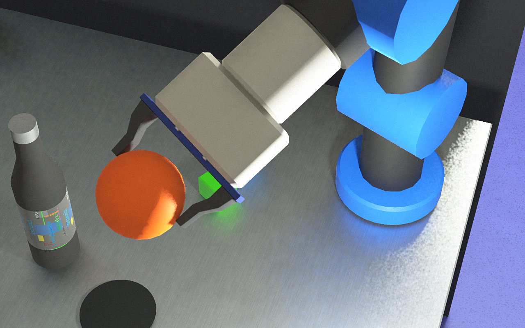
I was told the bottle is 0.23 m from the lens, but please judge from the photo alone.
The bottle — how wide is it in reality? about 0.059 m
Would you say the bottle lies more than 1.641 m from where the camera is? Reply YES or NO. NO
